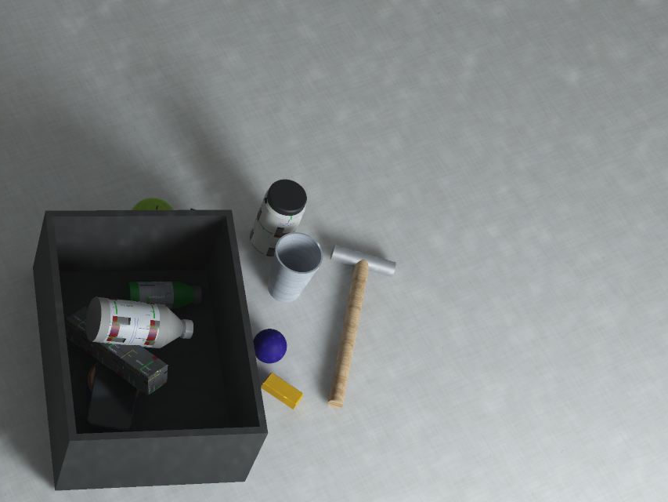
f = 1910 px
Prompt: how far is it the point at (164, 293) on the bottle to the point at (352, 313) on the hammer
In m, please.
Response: about 0.32 meters

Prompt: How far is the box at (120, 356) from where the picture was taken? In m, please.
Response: about 2.96 meters

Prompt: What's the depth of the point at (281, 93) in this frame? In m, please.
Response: about 3.45 meters

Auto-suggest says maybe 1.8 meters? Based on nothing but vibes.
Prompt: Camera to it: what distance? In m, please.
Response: about 3.45 meters

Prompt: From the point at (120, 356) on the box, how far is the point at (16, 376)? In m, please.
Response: about 0.18 meters

